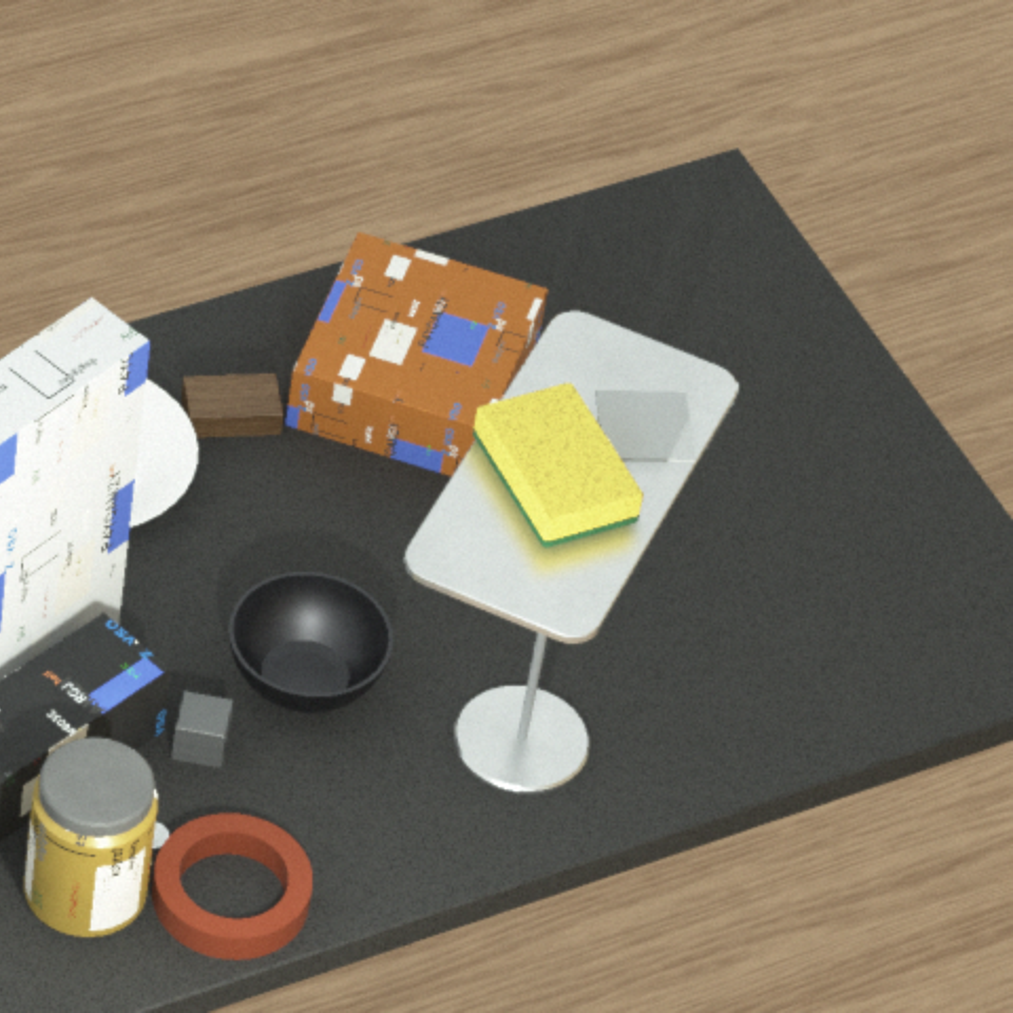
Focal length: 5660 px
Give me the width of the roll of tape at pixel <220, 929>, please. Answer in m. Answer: 0.11
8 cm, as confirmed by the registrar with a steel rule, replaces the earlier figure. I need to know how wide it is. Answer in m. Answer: 0.08
